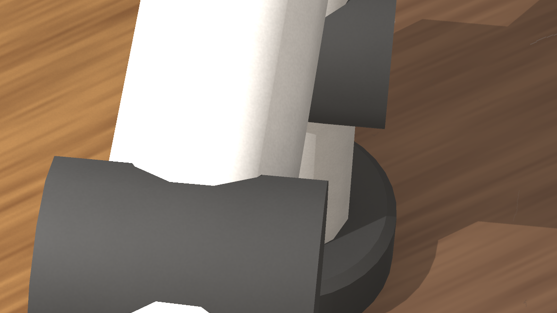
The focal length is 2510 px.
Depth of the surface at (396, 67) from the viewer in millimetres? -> 1098
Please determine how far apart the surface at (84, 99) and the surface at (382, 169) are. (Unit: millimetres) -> 143
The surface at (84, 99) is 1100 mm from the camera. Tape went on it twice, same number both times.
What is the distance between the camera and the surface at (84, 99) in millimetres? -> 1100
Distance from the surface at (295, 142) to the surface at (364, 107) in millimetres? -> 207
